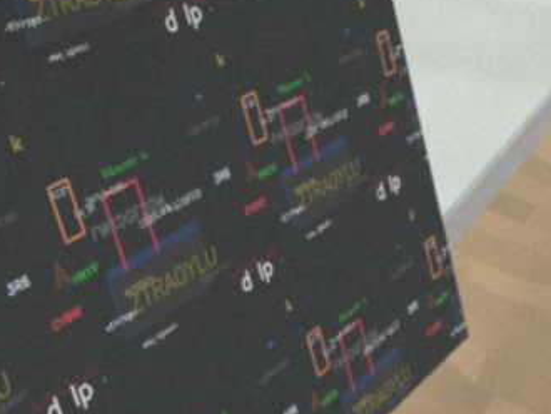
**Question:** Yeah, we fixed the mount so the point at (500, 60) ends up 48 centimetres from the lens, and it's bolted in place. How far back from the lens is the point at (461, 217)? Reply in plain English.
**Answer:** It's 41.9 centimetres away.

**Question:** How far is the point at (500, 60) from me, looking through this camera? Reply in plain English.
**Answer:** That's 48 centimetres.

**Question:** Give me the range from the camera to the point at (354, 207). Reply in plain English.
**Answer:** Depth: 26 centimetres.

